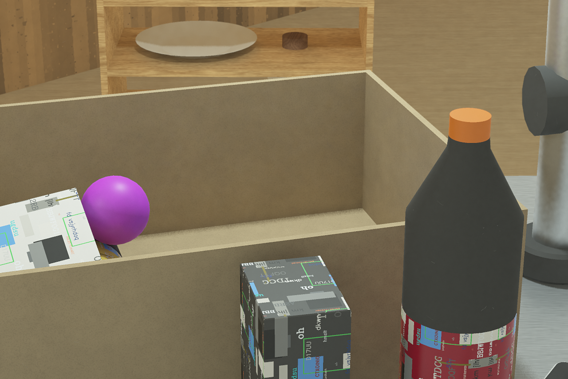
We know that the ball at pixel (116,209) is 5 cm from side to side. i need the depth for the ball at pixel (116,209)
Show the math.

Actual span ≈ 5.0 cm (from the question)
Opposite edges: (87, 220), (147, 198)
Apparent span = √((147 - 87)² + (220 - 198)²) = 64 px
Focal length ≈ 1340 px
Depth = focal length · actual span / apparent span = 1340 · 5.0 / 64 = 104.7 cm
